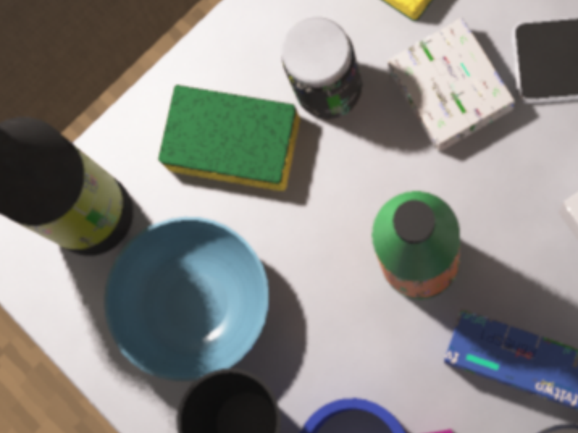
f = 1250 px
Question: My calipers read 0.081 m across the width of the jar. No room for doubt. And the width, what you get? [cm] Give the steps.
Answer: Physical span ≈ 8.1 cm (given)
Answer: 8.1 cm
